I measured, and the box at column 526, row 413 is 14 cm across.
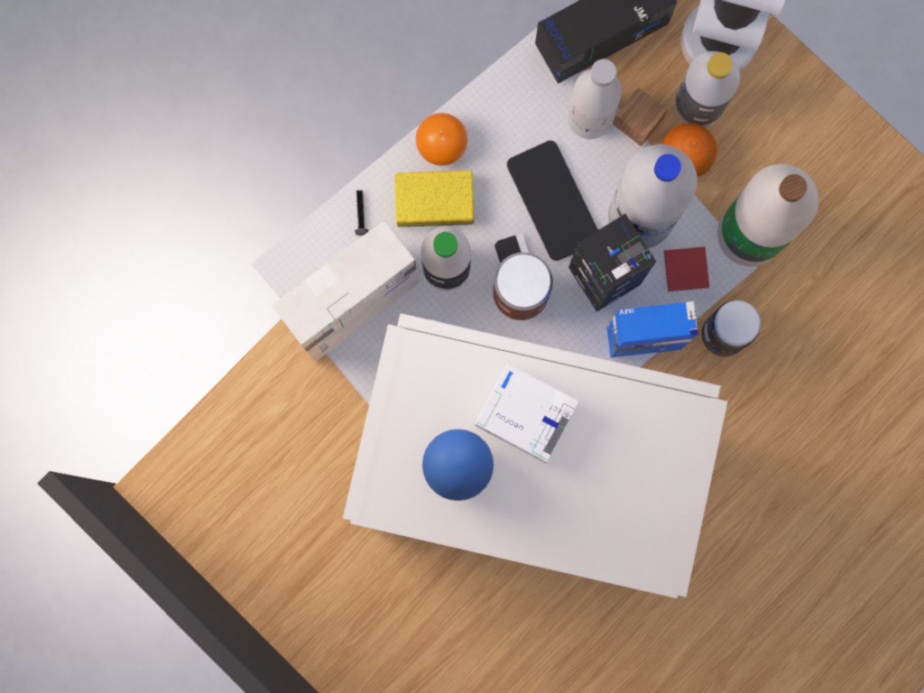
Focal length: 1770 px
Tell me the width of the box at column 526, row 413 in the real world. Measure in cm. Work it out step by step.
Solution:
Real size = 14.0 cm (as stated)
Answer: 14.0 cm
